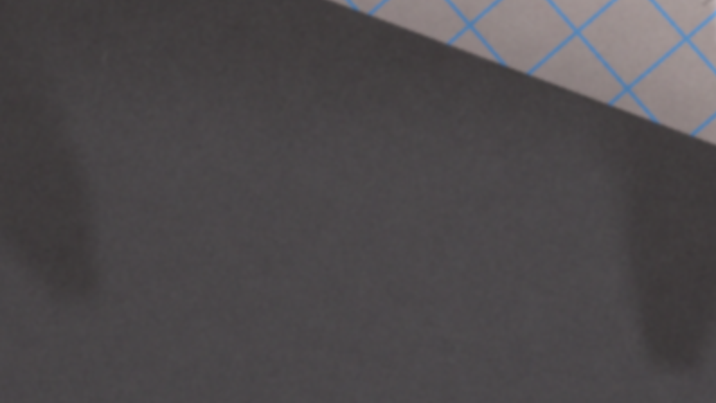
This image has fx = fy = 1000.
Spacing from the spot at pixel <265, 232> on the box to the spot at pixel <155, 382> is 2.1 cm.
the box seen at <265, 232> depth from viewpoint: 11.3 cm.
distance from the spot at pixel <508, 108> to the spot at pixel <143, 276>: 4.5 cm.
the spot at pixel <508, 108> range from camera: 10.9 cm.
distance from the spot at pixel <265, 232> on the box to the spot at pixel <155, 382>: 2.1 cm.
